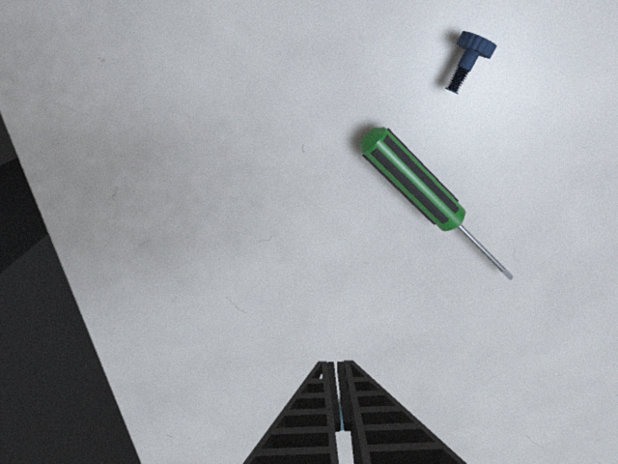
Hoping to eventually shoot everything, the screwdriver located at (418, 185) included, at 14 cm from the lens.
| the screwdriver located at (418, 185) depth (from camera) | 23.8 cm |
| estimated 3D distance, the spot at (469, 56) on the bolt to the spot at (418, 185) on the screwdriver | 7 cm |
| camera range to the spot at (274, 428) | 11 cm |
